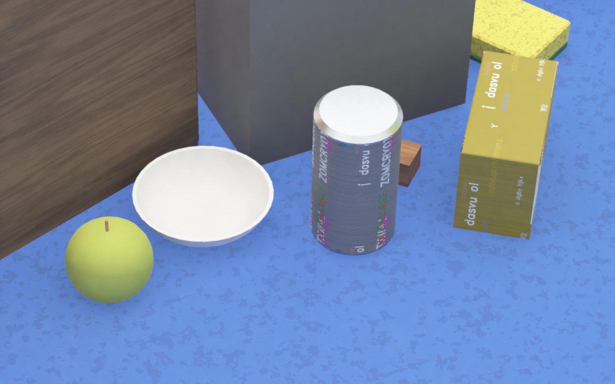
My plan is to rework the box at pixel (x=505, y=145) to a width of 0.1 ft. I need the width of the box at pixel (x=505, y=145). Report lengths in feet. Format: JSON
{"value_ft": 0.2}

